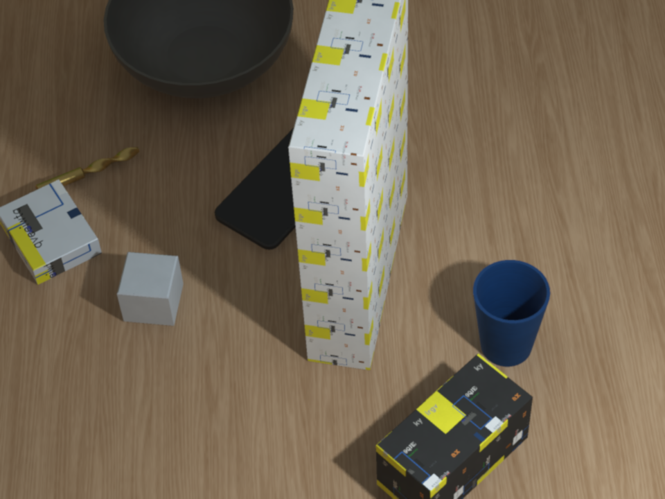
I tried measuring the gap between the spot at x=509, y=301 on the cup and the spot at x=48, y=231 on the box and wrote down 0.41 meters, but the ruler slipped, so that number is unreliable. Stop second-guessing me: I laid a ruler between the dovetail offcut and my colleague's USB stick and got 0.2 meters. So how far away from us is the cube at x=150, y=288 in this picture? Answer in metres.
Looks like 1.5 meters.

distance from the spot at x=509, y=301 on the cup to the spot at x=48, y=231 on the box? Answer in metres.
Around 0.45 meters.

